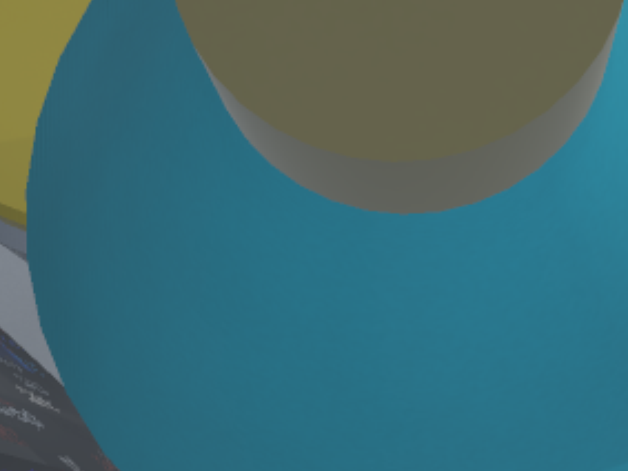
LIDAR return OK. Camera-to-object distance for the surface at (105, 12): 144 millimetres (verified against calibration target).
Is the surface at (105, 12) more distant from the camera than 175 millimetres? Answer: No.
